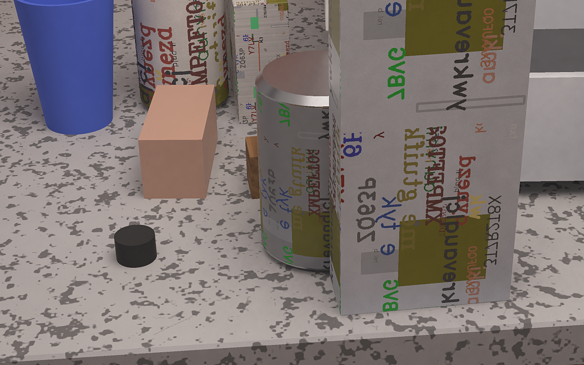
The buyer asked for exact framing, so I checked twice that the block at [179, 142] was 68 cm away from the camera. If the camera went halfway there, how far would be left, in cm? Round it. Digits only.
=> 34
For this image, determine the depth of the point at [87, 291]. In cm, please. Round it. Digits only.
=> 61
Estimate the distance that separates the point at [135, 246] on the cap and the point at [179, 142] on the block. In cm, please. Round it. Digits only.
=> 9
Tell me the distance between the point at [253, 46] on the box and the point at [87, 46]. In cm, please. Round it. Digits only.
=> 12
